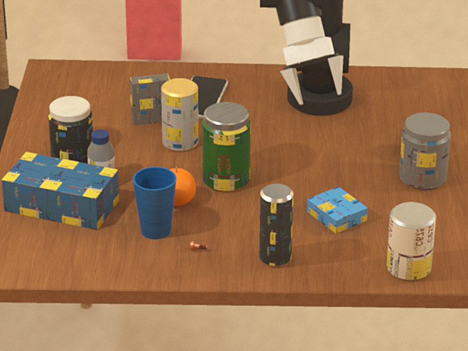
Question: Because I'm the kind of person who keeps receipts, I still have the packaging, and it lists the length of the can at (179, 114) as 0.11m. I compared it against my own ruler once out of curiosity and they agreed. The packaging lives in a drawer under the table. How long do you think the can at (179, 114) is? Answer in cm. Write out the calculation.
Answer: Real size = 11.0 cm (from the question)
Answer: 11.0 cm
